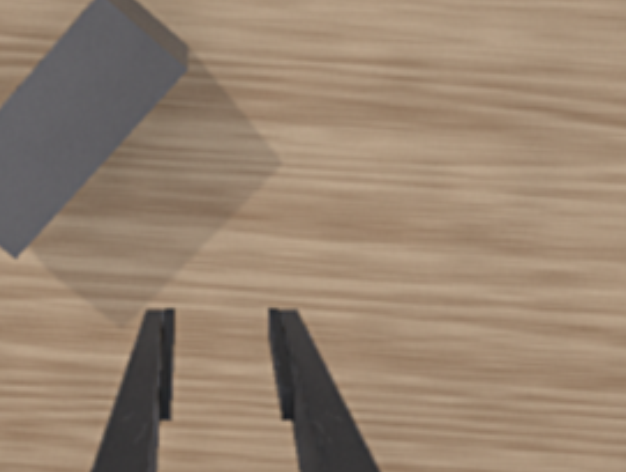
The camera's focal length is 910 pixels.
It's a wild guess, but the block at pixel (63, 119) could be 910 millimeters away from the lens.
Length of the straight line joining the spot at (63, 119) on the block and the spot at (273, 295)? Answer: approx. 74 millimeters
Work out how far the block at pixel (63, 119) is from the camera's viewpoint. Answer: approx. 182 millimeters
